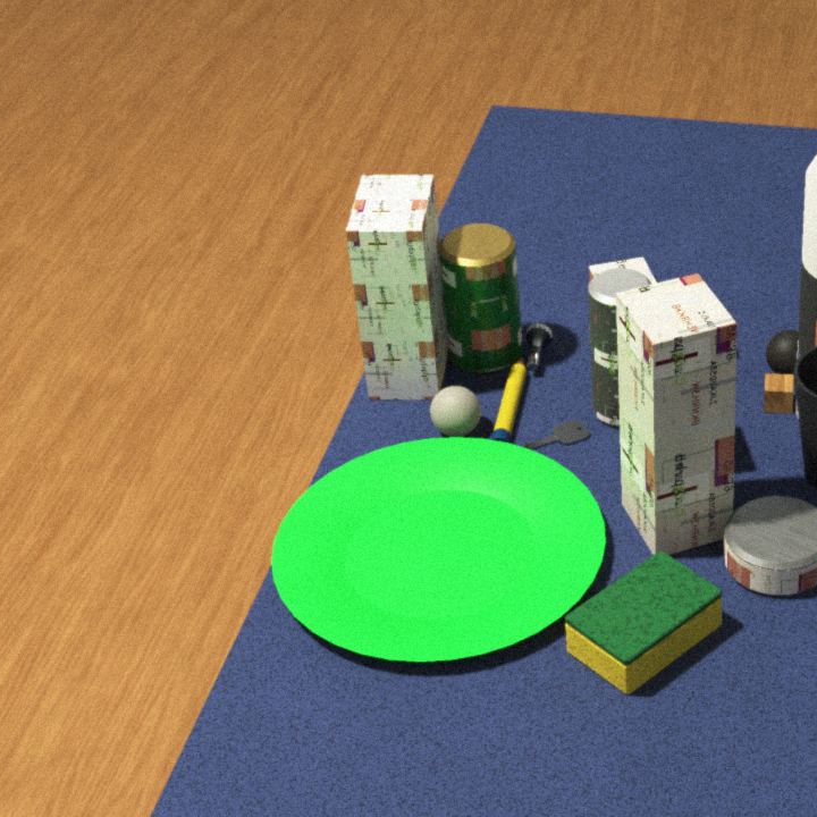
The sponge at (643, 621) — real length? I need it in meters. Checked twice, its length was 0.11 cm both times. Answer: 0.11 cm can't be right. It looks like about 0.11 meters.
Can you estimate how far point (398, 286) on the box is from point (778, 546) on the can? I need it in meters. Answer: 0.39 meters
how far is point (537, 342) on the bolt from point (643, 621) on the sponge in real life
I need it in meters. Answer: 0.39 meters
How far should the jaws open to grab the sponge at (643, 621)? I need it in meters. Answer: 0.07 meters
